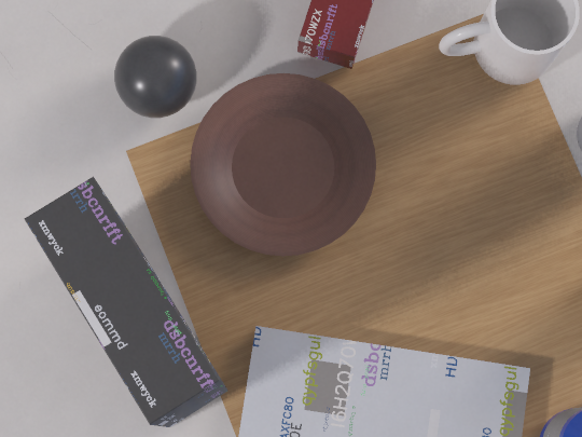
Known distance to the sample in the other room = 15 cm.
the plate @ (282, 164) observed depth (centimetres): 117
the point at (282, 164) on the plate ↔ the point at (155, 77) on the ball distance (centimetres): 13
